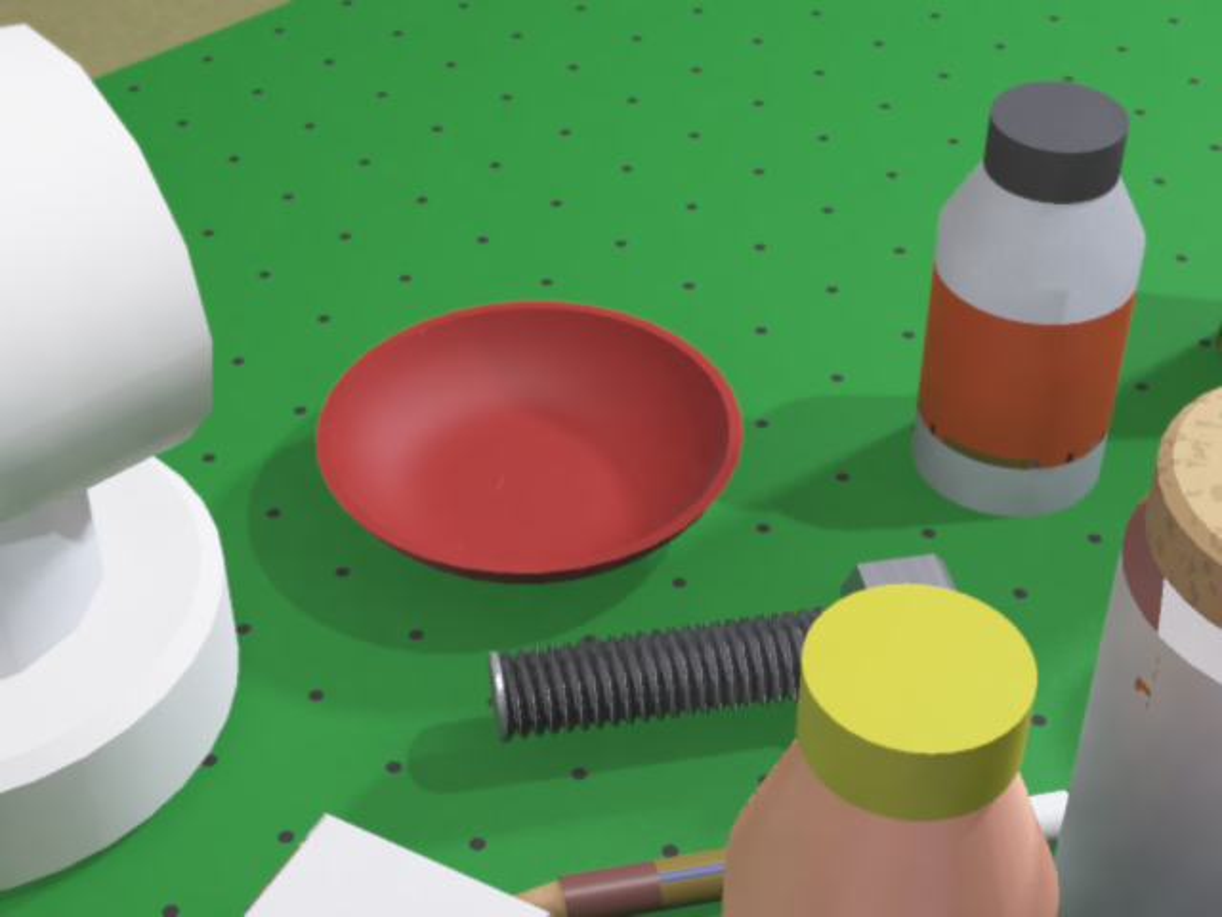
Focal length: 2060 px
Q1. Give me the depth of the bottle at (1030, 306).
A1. 454 mm

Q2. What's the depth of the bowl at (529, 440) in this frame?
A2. 509 mm

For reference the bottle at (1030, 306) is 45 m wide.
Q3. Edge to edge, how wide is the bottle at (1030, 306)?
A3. That 45 m doesn't fit this picture. I'd estimate 45 mm.

